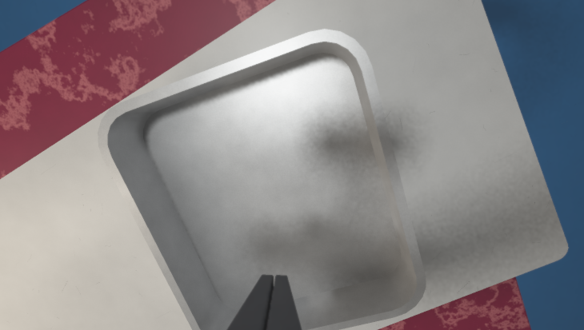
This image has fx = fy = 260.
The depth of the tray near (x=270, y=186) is 8.1 inches.
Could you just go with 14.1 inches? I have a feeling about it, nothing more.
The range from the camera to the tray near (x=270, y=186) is 8.1 inches.
